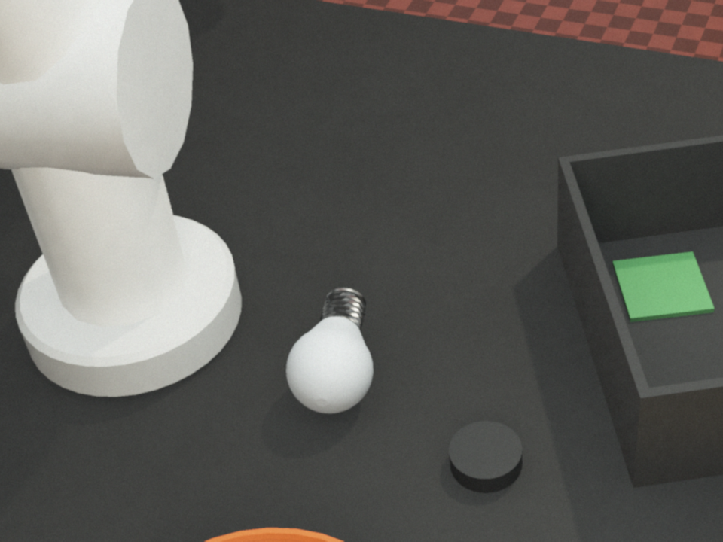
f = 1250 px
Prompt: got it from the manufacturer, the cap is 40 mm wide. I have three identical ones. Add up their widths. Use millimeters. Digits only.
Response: 120

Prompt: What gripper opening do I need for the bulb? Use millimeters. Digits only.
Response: 44

